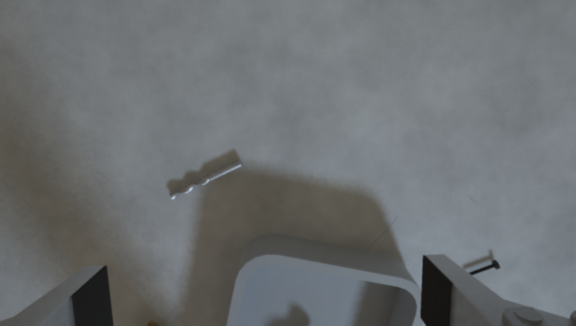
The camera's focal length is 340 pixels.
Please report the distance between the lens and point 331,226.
Looks like 27.7 cm.
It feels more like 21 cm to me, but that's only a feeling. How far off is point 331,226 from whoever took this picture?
The depth is 27.7 cm.
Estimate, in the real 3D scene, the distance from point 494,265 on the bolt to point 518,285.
Approximately 3.5 cm.
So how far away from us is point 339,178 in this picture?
Approximately 26.9 cm.
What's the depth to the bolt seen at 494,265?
That's 28.2 cm.
